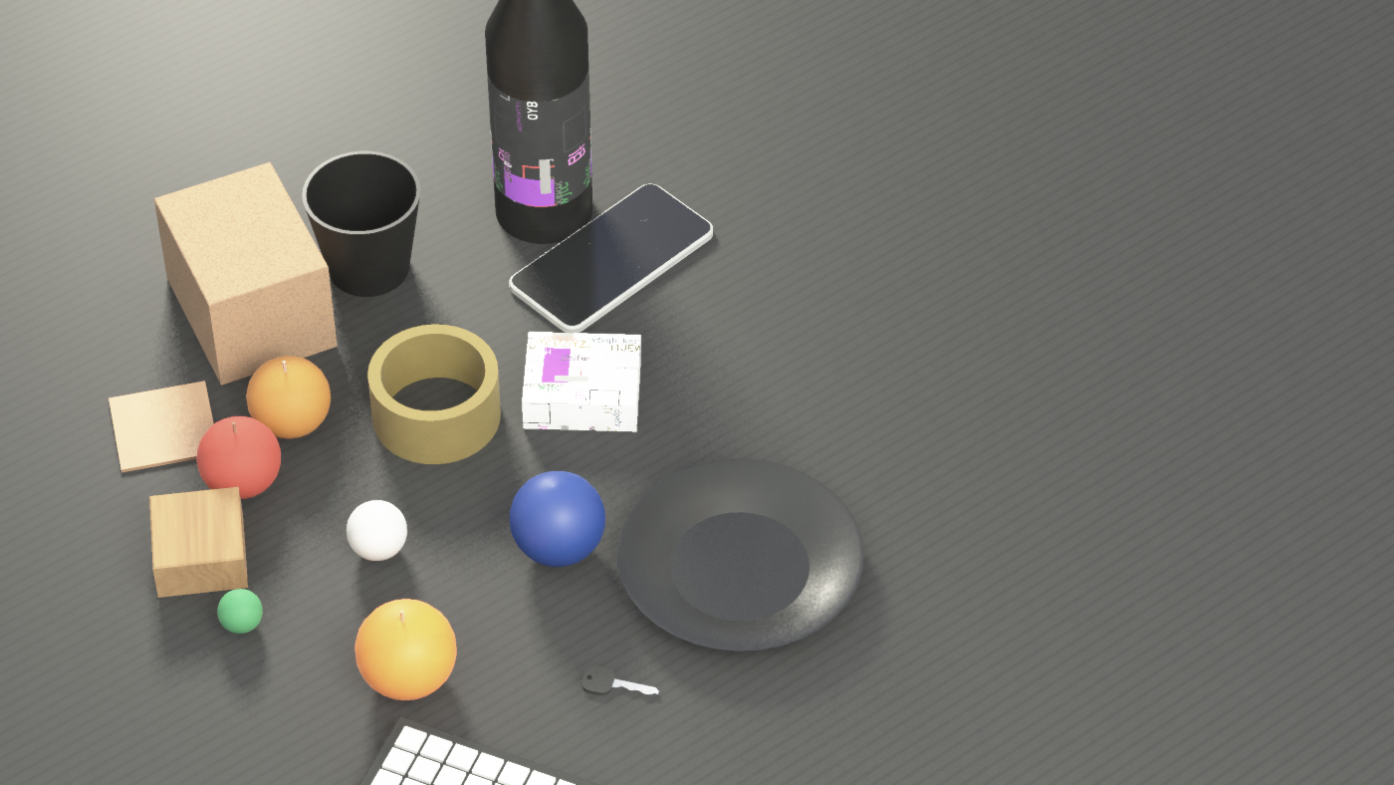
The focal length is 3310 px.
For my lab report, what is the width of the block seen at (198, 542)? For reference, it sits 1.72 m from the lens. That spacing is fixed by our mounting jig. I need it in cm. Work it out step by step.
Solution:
Depth = 172.0 cm (your figure)
Opposite edges: (152, 547), (244, 537)
Apparent size = √((244 - 152)² + (547 - 537)²) = 93 px
Real size = depth × apparent size / focal length = 172.0 × 93 / 3310 = 4.8 cm
